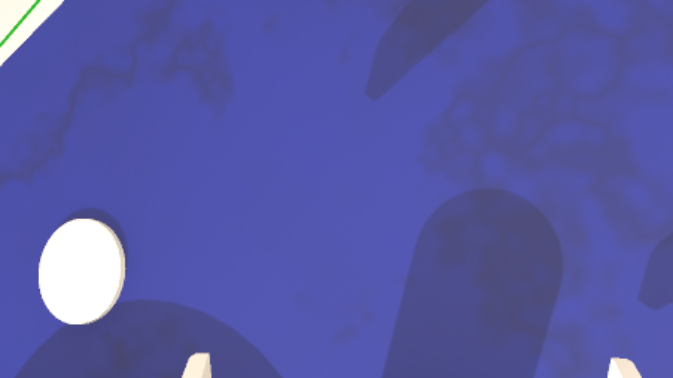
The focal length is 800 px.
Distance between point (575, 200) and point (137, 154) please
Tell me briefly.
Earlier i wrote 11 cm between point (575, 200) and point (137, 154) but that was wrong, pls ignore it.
The direct distance between point (575, 200) and point (137, 154) works out to 10.3 cm.
